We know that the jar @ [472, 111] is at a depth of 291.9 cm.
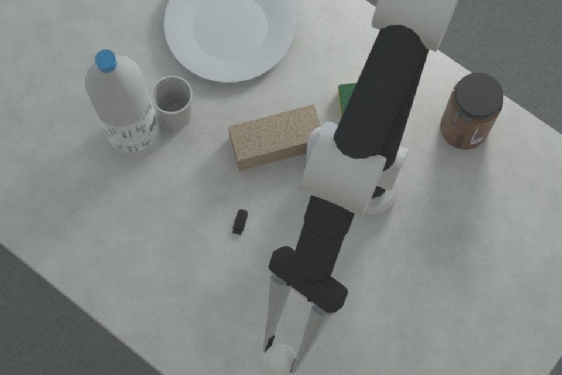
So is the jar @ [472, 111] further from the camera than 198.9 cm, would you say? yes
